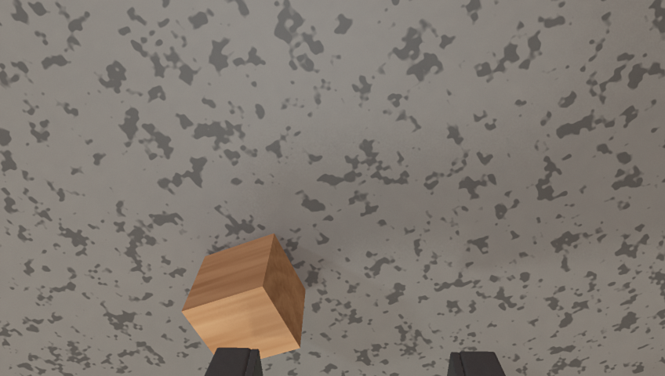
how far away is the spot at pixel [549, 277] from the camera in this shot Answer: 17.1 cm
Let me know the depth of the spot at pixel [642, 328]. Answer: 18.3 cm
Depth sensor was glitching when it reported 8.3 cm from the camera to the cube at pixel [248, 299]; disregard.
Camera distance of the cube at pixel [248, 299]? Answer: 14 cm
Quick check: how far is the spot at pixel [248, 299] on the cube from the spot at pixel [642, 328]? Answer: 16.1 cm
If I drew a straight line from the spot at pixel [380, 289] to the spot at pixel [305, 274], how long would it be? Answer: 3 cm
